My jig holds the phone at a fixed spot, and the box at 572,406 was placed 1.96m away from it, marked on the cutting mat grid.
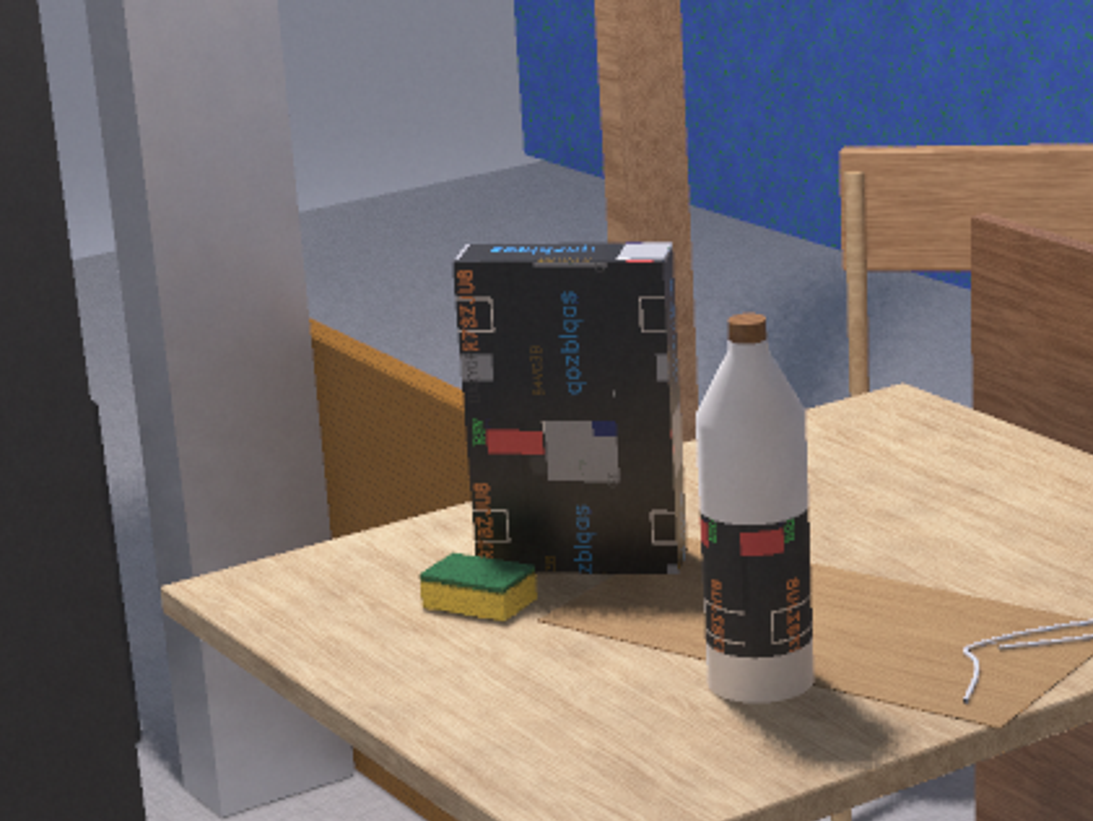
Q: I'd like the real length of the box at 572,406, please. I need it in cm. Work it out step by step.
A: Depth = 196.0 cm, as given
Edge pixels: (562, 246), (577, 573)
Span in pixels = sqrt((577 - 562)**2 + (573 - 246)**2) = 327 px
Focal length ~ 2890 px
True span = depth * span in pixels / focal length = 196.0 * 327 / 2890 = 22.2 cm
